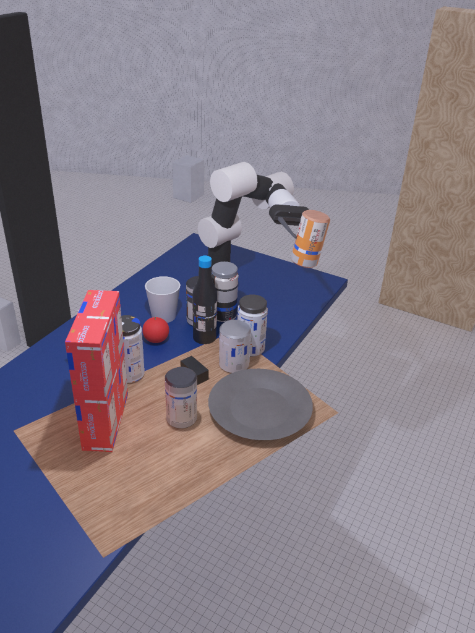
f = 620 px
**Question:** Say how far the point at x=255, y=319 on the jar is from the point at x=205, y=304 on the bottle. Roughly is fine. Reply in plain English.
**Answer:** It's about 5 in.

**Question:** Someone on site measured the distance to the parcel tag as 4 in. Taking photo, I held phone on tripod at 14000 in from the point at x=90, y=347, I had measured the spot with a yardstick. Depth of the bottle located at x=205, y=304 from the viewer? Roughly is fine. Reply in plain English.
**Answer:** That's 59 in.

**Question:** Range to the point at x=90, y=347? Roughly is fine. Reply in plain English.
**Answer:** 14000 in can't be right. It looks like about 43 in.

